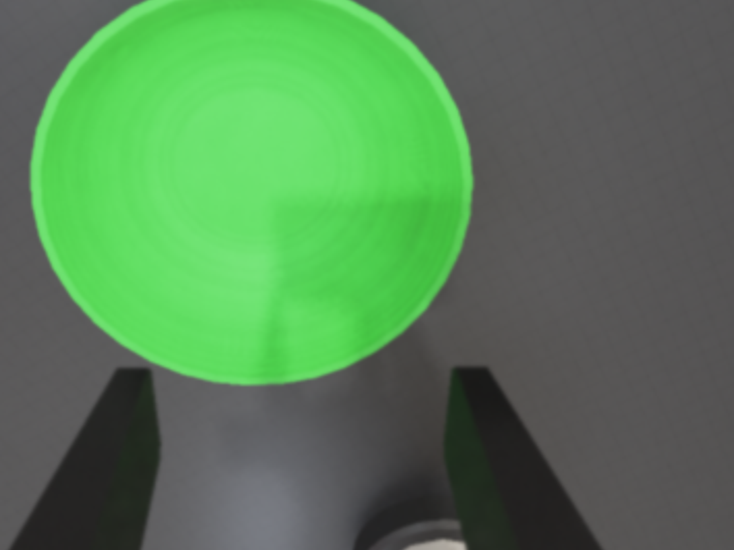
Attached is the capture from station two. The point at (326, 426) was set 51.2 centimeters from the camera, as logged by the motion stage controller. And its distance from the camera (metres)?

0.512 metres.

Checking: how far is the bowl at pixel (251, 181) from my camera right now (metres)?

0.408 metres.

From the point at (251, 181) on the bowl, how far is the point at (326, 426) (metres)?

0.196 metres.

